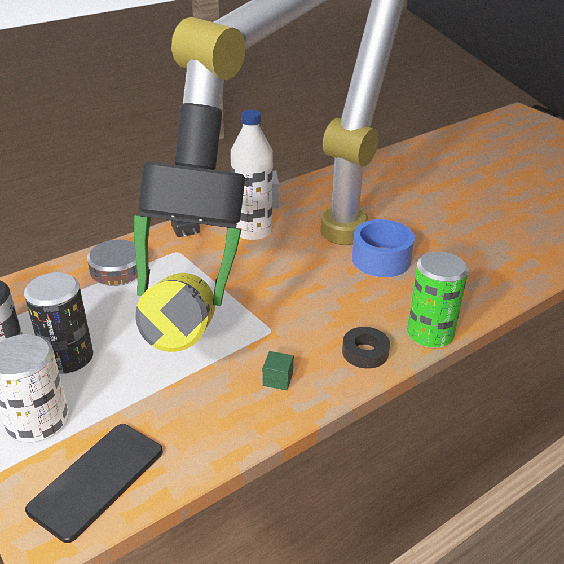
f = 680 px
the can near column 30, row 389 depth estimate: 75.3 centimeters
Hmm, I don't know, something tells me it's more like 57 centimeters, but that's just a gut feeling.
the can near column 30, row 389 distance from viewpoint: 75.3 centimeters
